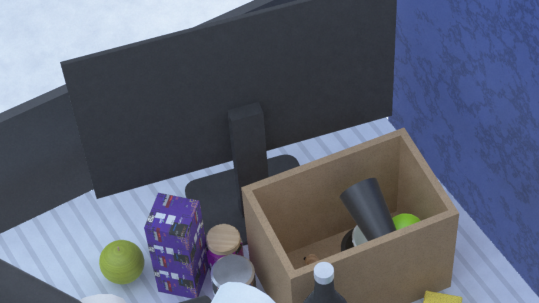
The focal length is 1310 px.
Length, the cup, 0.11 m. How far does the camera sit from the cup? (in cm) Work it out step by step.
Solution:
Physical size ≈ 11.0 cm (as stated)
Edges: (356, 183), (377, 237)
Size in the image = sqrt((377 - 356)^2 + (237 - 183)^2) = 58 px
Depth = focal length * physical size / size in the image = 1310 * 11.0 / 58 = 248.4 cm
